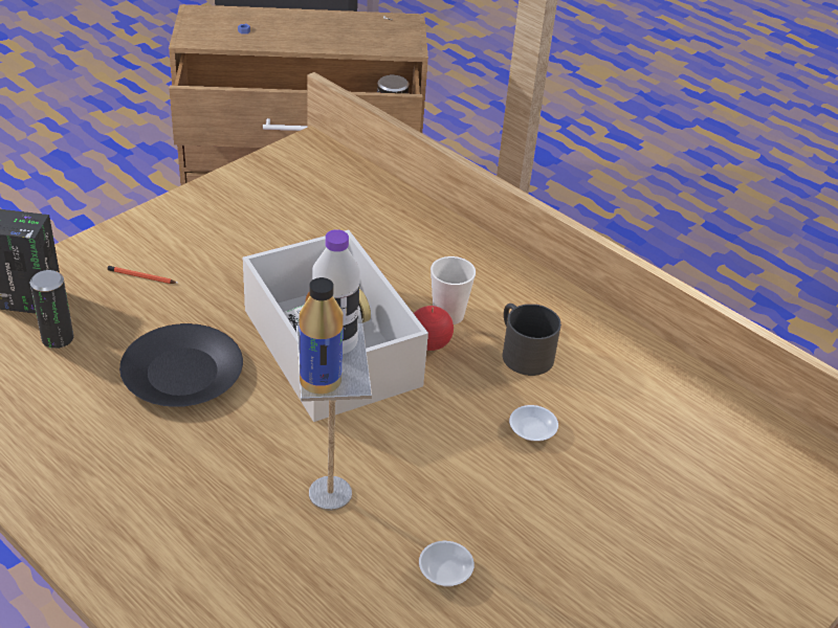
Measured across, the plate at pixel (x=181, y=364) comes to 0.2 m.
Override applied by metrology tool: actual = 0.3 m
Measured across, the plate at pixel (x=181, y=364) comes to 0.3 m.
